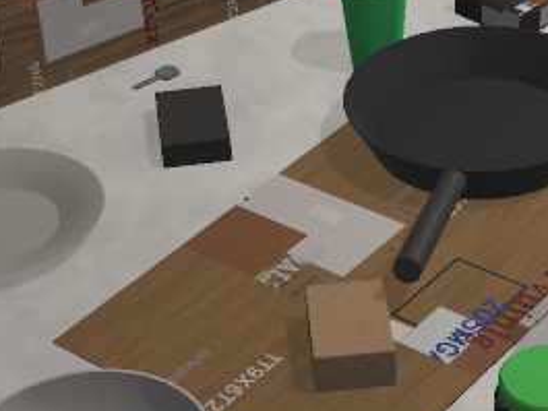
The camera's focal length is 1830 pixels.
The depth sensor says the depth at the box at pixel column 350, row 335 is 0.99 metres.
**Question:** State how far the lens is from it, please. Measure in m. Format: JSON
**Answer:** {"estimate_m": 0.99}

